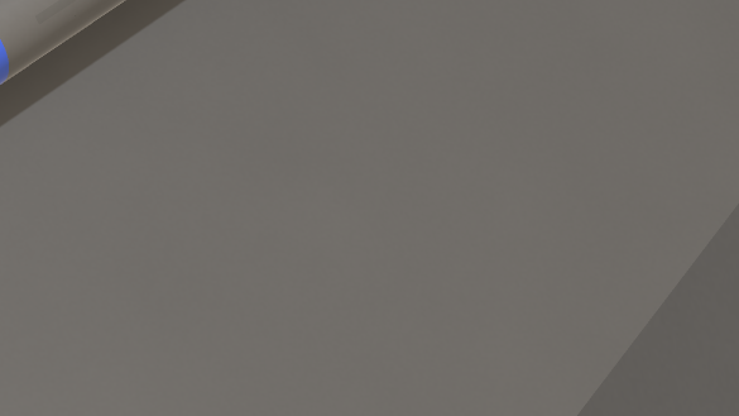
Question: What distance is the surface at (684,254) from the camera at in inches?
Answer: 21 in.

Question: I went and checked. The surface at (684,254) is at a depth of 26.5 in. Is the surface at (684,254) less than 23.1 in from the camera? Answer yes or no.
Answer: No.

